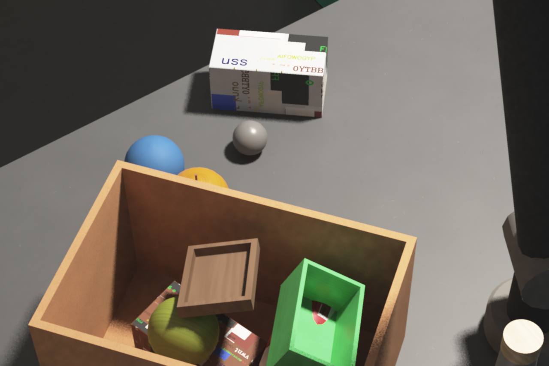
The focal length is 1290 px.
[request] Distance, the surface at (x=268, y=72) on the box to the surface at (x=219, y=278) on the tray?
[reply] 34.2 cm.
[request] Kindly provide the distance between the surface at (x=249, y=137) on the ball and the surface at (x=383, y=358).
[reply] 37.5 cm.
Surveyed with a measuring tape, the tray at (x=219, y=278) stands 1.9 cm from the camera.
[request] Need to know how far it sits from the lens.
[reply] About 120.7 cm, going by the photo. Is 1.9 cm a typo?
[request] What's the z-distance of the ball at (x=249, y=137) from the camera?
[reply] 145.3 cm.
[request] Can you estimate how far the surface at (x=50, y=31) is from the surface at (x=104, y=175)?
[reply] 135.9 cm.
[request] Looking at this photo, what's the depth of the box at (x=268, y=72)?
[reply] 146.9 cm.
